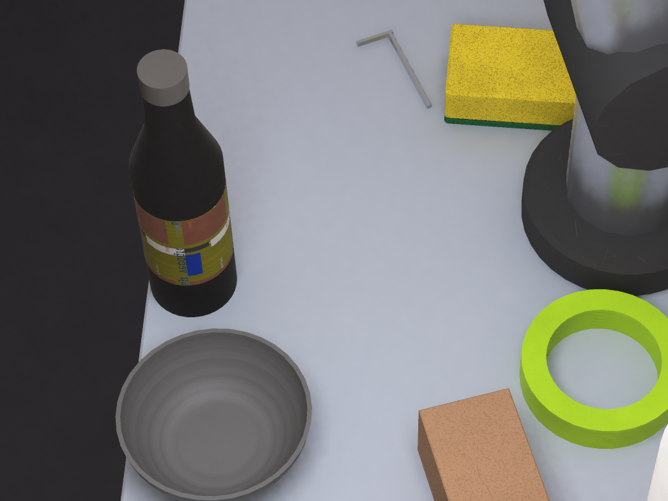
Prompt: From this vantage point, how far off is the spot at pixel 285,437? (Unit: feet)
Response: Approx. 4.3 feet.

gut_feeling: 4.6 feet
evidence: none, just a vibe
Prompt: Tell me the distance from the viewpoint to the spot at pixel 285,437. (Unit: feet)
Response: Approx. 4.3 feet.

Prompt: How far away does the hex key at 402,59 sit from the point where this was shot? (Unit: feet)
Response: Approx. 4.9 feet.

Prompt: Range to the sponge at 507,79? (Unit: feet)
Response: Approx. 4.7 feet.

